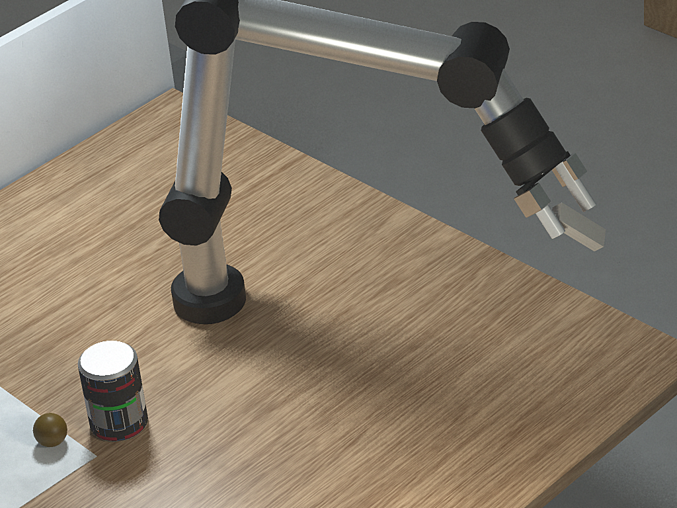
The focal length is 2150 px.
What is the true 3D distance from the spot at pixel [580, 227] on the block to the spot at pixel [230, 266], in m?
0.5 m
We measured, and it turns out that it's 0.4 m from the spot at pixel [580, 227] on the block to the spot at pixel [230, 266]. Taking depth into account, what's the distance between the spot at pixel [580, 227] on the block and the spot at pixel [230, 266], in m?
0.4 m
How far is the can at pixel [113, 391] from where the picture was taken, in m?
2.1 m
